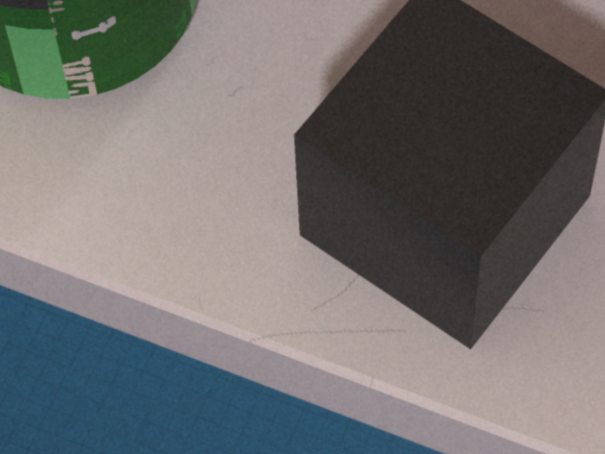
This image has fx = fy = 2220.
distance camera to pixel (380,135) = 53.2 cm
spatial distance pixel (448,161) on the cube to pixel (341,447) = 105 cm
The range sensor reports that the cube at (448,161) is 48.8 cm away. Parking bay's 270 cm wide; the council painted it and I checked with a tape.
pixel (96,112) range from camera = 55.4 cm
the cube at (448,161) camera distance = 48.8 cm
